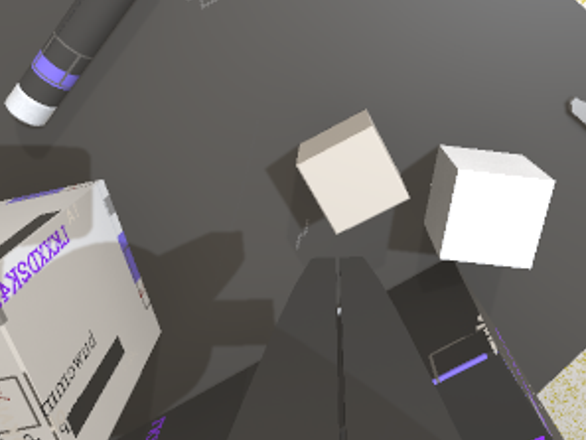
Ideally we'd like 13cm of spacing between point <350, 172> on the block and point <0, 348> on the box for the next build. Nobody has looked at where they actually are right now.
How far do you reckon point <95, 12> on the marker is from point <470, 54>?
Around 12.2cm.
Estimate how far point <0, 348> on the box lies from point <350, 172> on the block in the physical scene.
Around 10.6cm.
